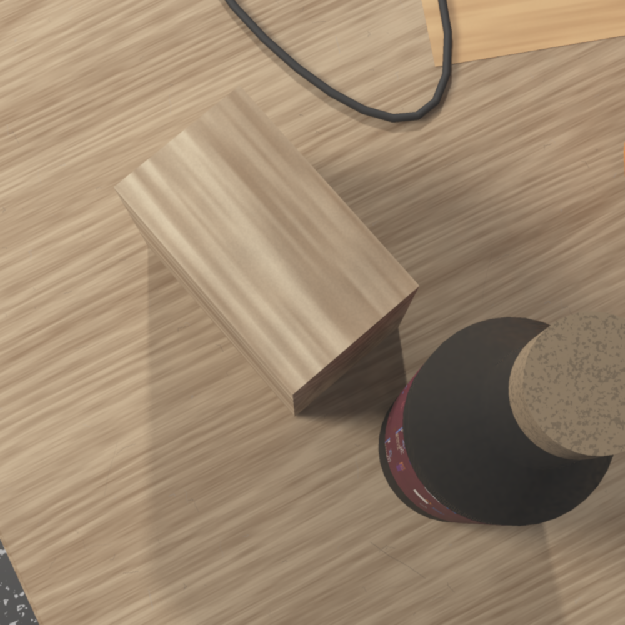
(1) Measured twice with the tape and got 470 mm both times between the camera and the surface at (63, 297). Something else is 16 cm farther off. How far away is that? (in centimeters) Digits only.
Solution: 63
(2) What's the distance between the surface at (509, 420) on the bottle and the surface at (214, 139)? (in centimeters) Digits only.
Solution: 17.7
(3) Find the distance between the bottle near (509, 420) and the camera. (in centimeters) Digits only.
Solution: 25.8
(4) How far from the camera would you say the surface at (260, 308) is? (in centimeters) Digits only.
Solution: 38.2
